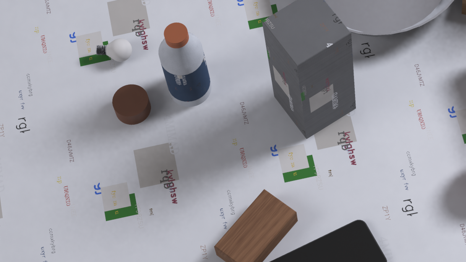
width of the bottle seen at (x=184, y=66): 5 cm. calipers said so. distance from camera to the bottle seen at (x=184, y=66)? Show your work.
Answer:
Physical size ≈ 5.0 cm (given)
Opposite edges: (162, 70), (204, 58)
Apparent size = √((204 - 162)² + (70 - 58)²) = 44 px
Focal length ≈ 1510 px
Distance = focal length × physical size / apparent size = 1510 × 5.0 / 44 = 171.6 cm
